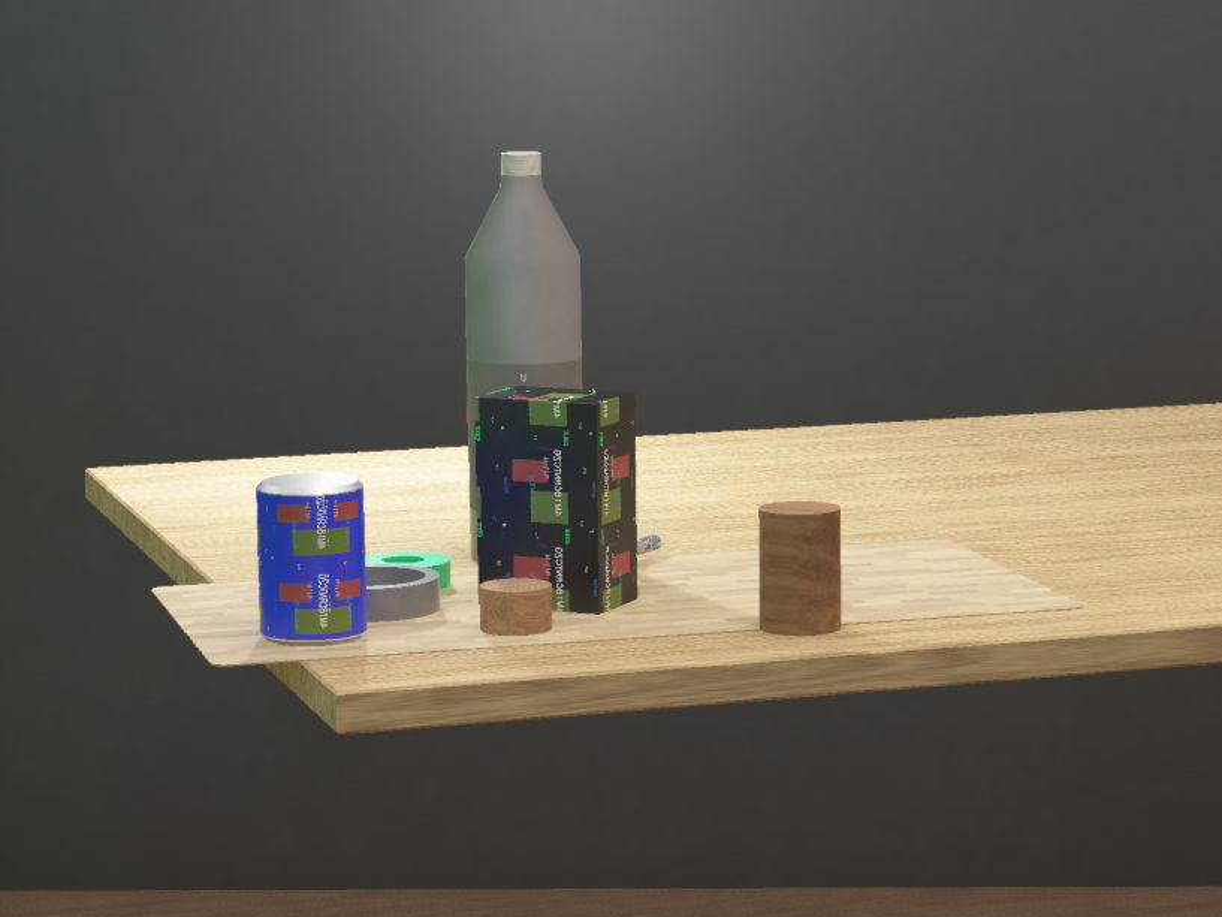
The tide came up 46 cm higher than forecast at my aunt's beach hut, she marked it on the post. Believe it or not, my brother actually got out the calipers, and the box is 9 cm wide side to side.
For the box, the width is 9 cm.
